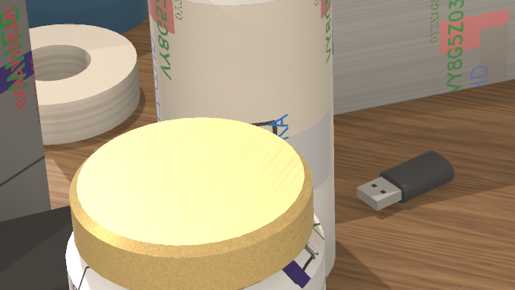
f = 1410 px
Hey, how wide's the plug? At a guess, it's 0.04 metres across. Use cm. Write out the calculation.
Depth ~ 53.1 cm
Edge pixels: (397, 165), (412, 198)
Size in pixels = sqrt((412 - 397)**2 + (198 - 165)**2) = 36 px
Real size = depth * size in pixels / focal length = 53.1 * 36 / 1410 = 1.4 cm
